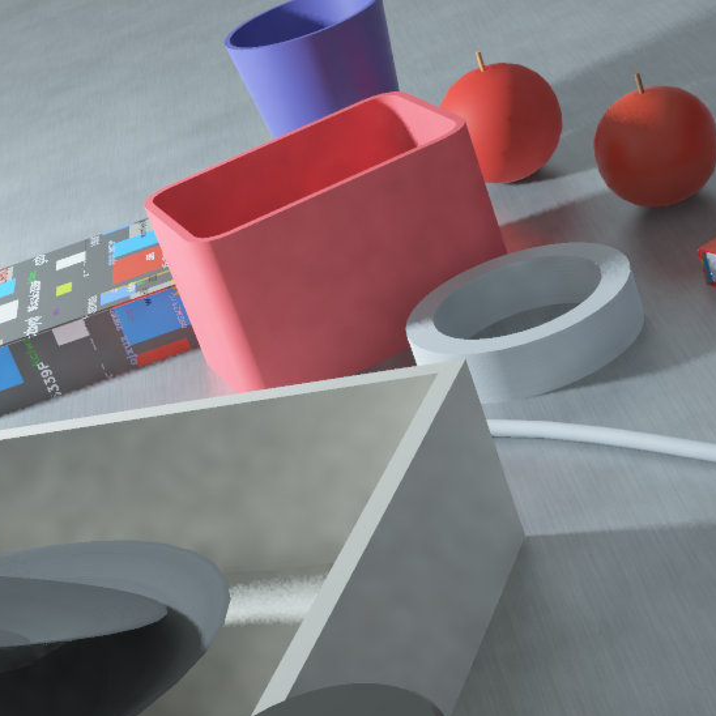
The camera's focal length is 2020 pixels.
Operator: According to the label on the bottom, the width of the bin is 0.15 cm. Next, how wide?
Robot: 0.15 cm can't be right. It looks like about 0.152 metres.
